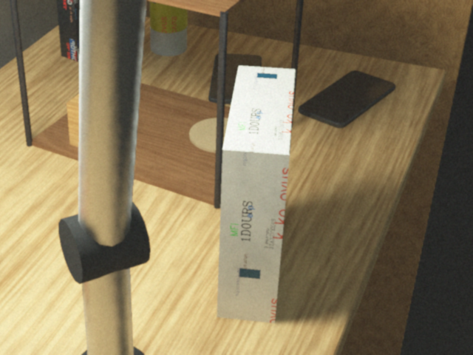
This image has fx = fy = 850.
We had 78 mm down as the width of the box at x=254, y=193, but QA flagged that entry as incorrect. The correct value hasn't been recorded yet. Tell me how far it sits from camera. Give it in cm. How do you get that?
True size ≈ 5.9 cm
Edges: (221, 191), (285, 196)
Apparent size = √((285 - 221)² + (196 - 191)²) = 64 px
Distance from the camera = focal length · true size / apparent size = 850 · 5.9 / 64 = 78.4 cm
